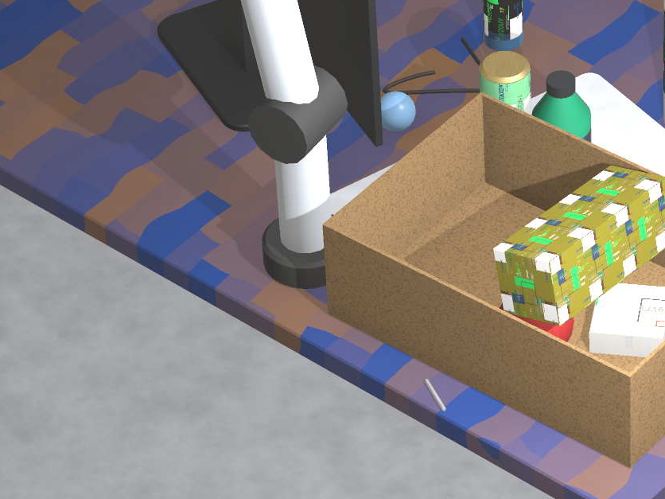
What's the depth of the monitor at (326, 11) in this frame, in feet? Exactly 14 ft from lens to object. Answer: 14
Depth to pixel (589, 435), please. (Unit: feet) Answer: 13.2
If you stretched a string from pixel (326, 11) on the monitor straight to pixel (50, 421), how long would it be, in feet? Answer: 4.4
